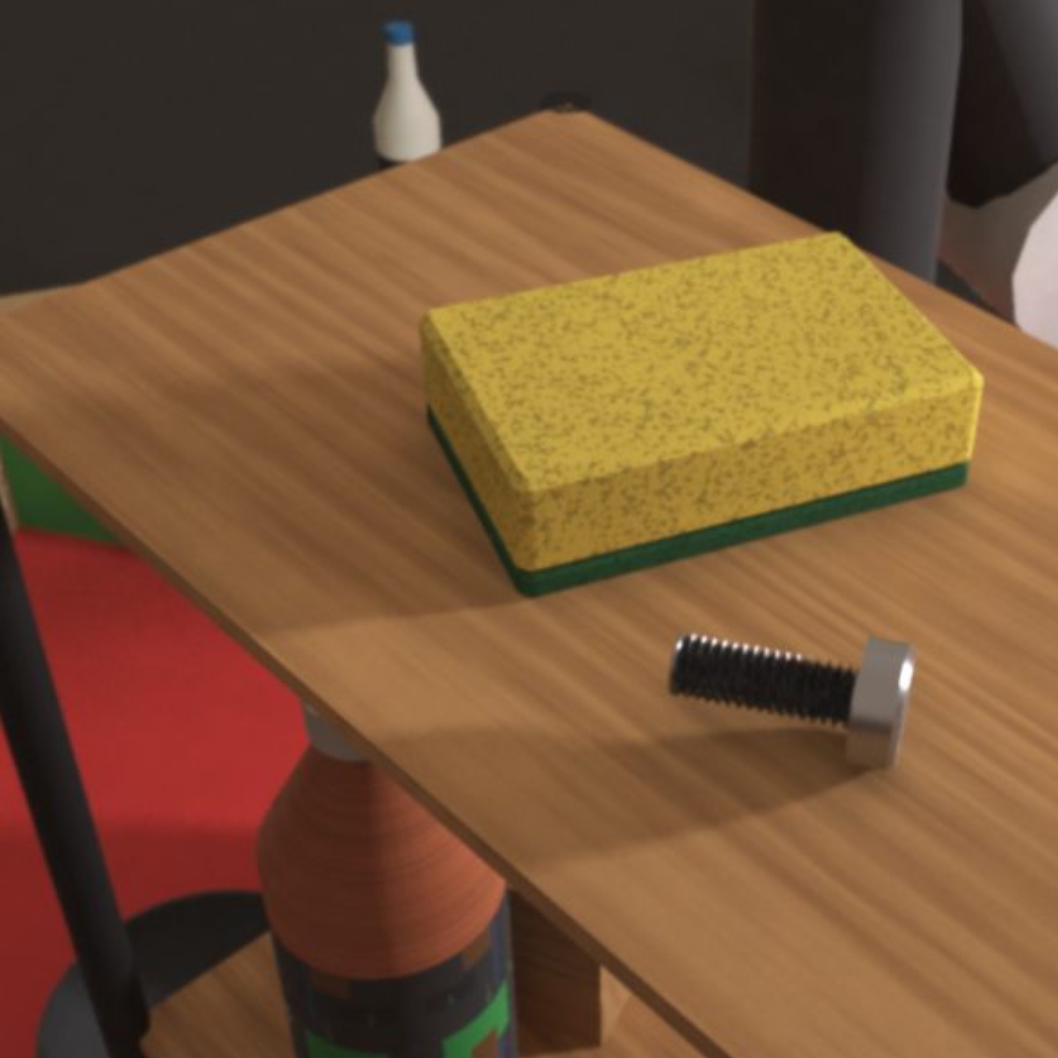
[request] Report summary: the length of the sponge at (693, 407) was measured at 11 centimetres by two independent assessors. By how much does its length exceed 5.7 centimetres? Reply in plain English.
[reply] That comes to 5.3 centimetres.
